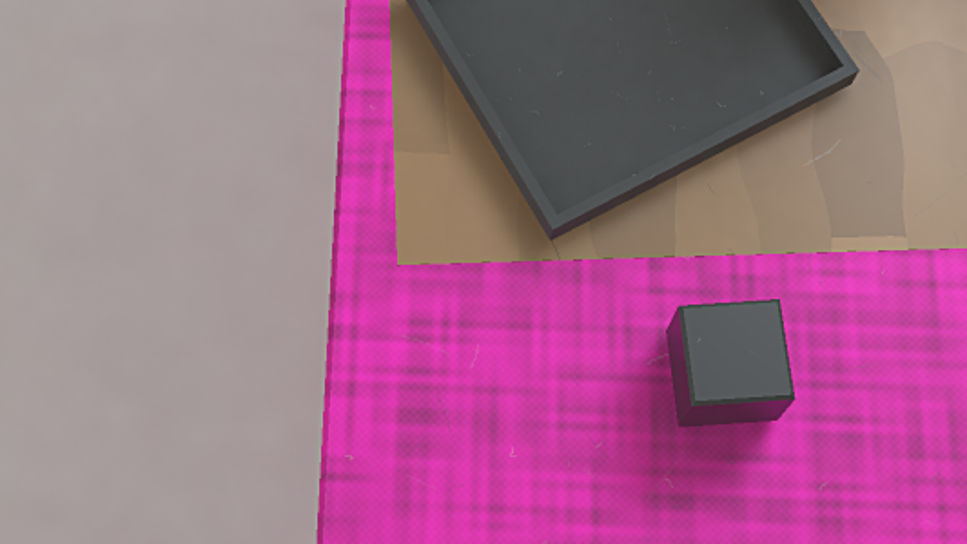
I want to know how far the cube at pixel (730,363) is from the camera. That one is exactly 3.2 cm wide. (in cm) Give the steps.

Real size = 3.2 cm (from the question)
Edge pixels: (672, 366), (788, 359)
Size in pixels = √((788 - 672)² + (366 - 359)²) = 116 px
Focal length ≈ 1780 px
Distance from the camera = focal length × real size / size in pixels = 1780 × 3.2 / 116 = 49.1 cm
